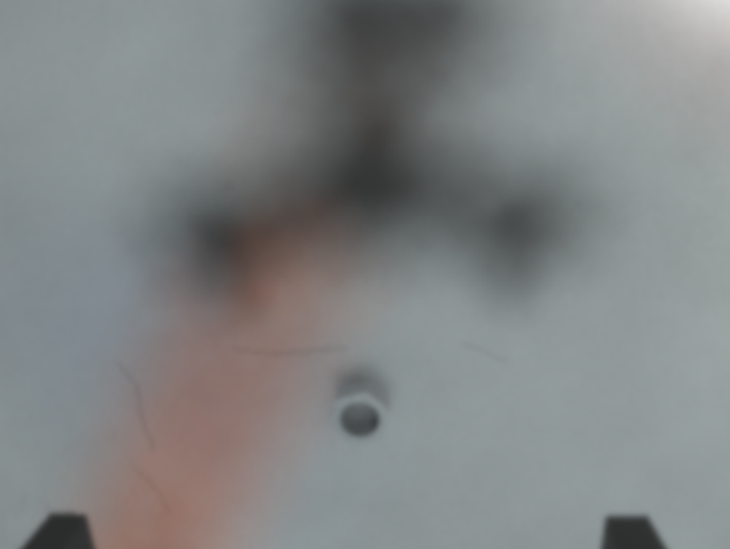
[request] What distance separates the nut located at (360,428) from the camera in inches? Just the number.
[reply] 5.2
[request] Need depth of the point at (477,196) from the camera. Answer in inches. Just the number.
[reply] 4.7
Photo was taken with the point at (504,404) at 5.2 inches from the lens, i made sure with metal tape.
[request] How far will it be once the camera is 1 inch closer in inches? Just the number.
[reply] 4.2
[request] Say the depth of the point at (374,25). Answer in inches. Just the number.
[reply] 4.4
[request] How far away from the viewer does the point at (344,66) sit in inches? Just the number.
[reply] 4.5
